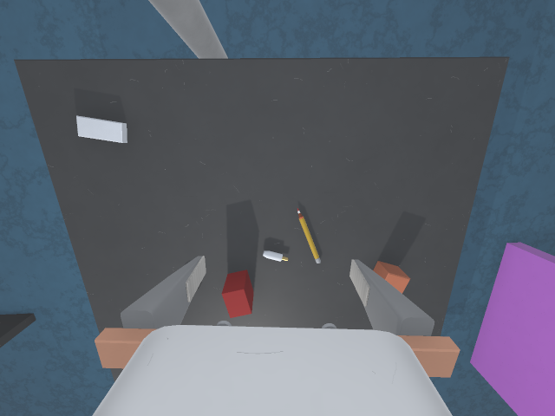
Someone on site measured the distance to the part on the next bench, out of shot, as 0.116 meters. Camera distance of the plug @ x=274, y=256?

Its depth is about 0.353 meters.

